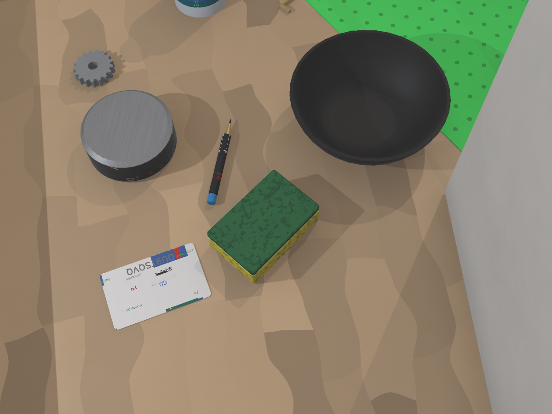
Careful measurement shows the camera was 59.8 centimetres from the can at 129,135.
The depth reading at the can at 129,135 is 59.8 centimetres.
